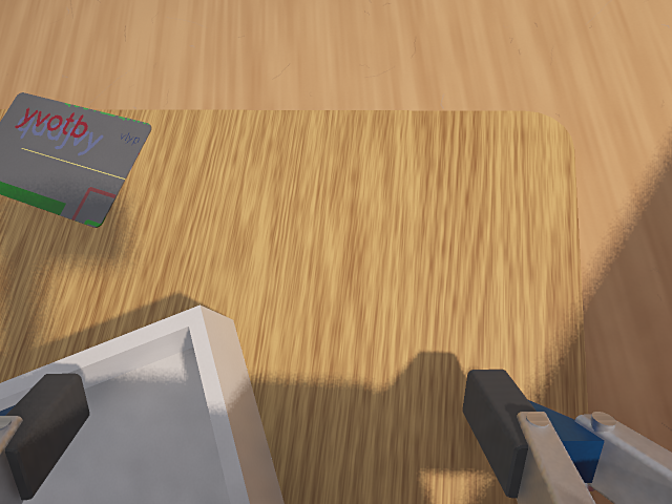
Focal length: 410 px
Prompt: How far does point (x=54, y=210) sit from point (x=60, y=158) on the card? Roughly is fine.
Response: ~1 inch

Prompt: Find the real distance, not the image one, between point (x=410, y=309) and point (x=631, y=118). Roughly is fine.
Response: ~4 inches

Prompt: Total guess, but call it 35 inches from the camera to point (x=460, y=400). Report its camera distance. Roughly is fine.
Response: ~5 inches

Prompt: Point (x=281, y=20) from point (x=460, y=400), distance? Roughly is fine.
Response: ~7 inches

